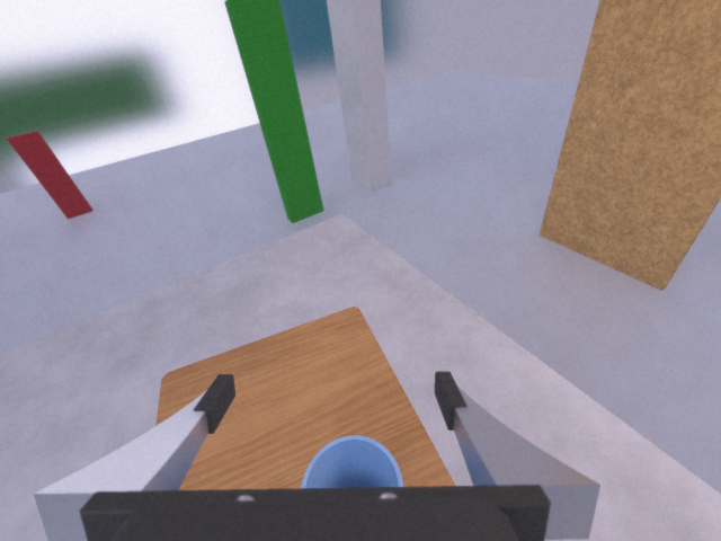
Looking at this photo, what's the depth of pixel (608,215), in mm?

1410 millimetres

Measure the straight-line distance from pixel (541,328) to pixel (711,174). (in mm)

728 millimetres

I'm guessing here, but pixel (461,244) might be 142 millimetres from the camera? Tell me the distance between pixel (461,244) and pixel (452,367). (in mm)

1486 millimetres

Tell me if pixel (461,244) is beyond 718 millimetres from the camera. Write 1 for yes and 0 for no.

1

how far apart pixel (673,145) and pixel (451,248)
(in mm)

905 millimetres

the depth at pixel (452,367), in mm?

369 millimetres

